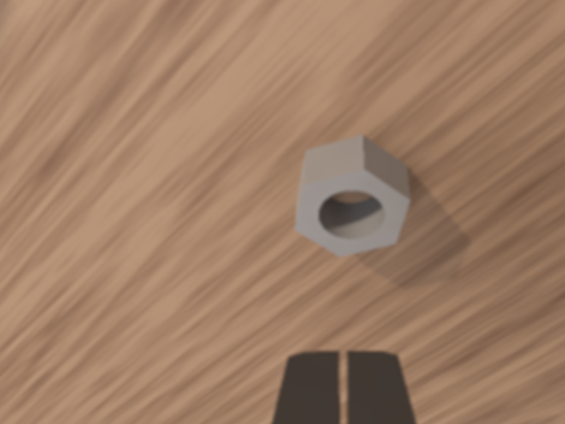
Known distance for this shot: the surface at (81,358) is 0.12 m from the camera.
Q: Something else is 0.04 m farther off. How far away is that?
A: 0.16 m
